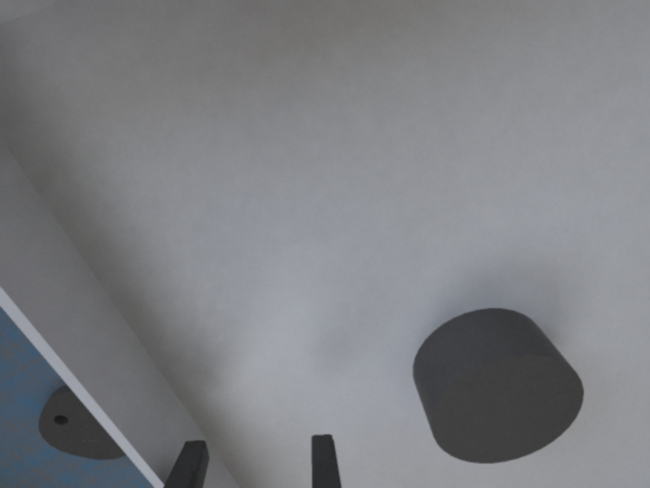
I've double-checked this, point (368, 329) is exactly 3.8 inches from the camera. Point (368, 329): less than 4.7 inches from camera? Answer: Yes
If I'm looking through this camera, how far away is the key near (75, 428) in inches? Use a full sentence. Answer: The key near (75, 428) sits 4.1 inches from the camera.
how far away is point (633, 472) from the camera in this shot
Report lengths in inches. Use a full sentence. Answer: Along the camera's viewing axis, point (633, 472) is 5.2 inches out.
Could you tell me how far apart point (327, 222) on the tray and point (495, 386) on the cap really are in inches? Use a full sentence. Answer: Between point (327, 222) on the tray and point (495, 386) on the cap, the distance is 1.9 inches.
